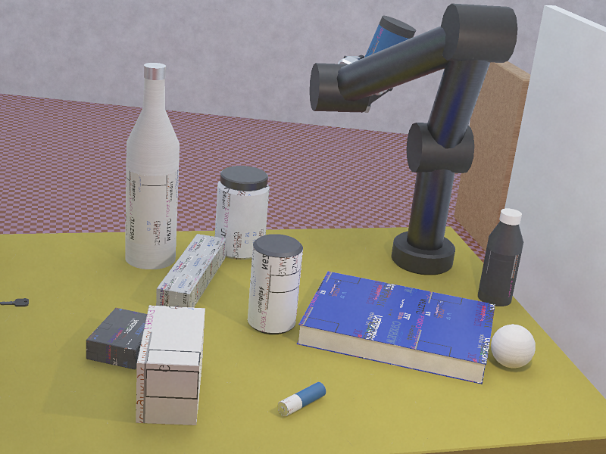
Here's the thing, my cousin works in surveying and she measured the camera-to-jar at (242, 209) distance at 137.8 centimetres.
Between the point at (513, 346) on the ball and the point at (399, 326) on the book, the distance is 14.9 centimetres.
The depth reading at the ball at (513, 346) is 116.8 centimetres.
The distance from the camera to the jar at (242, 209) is 137.8 centimetres.
